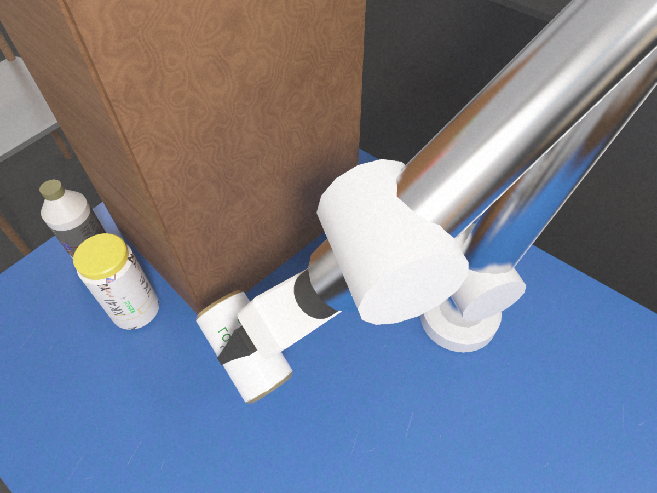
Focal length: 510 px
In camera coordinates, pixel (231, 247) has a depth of 703 millimeters.
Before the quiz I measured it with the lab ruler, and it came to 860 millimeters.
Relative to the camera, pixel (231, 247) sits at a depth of 860 millimeters.
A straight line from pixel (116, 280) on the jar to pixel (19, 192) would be 2028 millimeters long.
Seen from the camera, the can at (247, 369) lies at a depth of 713 millimeters.
